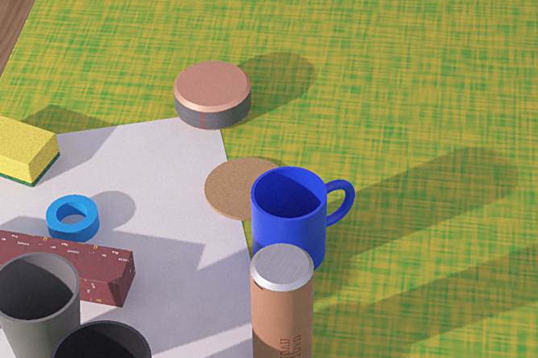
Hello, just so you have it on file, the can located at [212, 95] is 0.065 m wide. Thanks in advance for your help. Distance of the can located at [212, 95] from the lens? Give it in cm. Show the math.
Real size ~ 6.5 cm (from the question)
Endpoints: (174, 95), (250, 95)
Apparent size = 250 - 174 = 76 px
Focal length ~ 1210 px
Depth = focal length * real size / apparent size = 1210 * 6.5 / 76 = 103.5 cm
